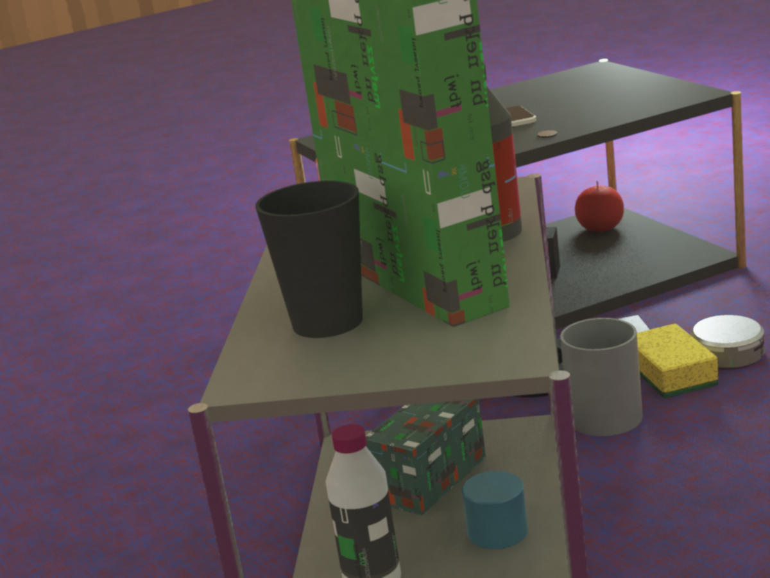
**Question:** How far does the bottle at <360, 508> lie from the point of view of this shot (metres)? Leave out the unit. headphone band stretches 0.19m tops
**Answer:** 1.153

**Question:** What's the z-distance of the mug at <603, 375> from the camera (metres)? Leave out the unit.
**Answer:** 1.392

